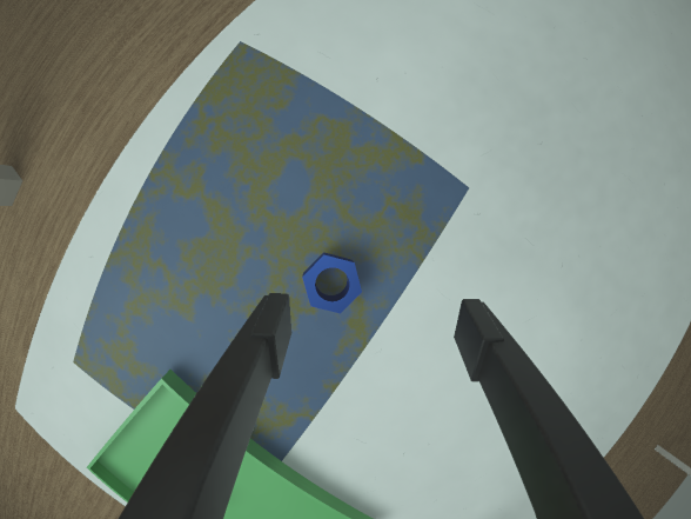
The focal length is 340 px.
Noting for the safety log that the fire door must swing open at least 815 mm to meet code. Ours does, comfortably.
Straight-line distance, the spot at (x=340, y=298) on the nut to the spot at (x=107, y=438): 296 mm.
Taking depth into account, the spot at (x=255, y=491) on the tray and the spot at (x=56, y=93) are 1612 mm apart.
